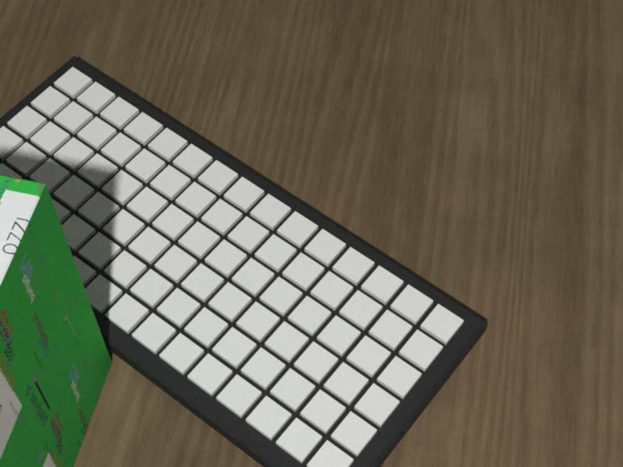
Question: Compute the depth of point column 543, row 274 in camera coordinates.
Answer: 59.5 centimeters

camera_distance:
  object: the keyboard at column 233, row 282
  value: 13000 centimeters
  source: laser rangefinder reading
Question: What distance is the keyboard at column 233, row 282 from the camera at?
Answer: Roughly 57.8 centimeters. The 13000 centimeters figure must have the wrong number or unit.

